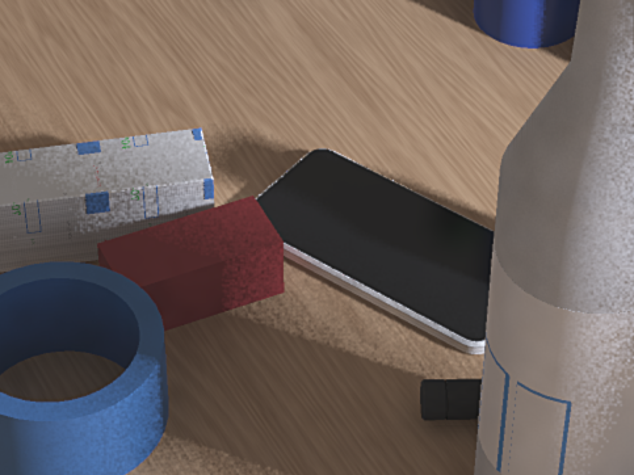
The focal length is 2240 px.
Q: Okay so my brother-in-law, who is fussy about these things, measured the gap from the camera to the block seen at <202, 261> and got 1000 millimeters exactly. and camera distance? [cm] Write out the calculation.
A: Distance ≈ 100.0 cm (your figure)
No estimate is needed, so the answer is 100.0 cm.
